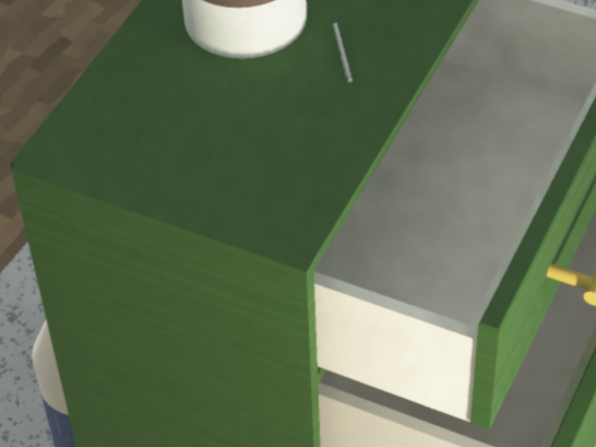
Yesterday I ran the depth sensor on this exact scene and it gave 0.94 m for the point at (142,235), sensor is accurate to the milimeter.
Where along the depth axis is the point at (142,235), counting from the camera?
According to the information above, 0.94 m.
